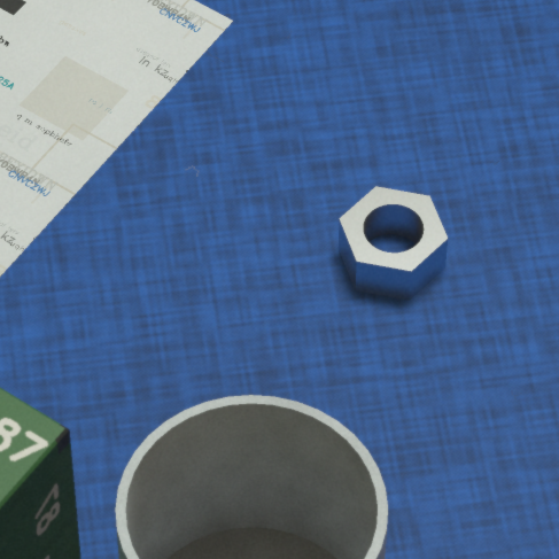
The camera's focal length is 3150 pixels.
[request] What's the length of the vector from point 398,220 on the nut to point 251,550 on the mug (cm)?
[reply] 13.6 centimetres
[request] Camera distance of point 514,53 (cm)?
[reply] 112.1 centimetres
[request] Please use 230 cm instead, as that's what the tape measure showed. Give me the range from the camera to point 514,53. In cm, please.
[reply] 230 centimetres
